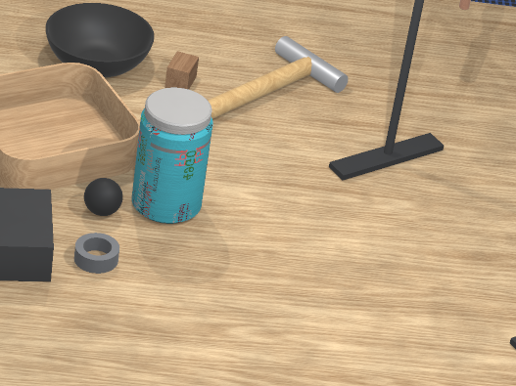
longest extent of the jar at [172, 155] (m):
0.16
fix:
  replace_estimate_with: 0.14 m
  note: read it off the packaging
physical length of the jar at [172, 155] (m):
0.14
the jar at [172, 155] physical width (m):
0.07
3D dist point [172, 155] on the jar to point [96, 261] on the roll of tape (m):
0.13
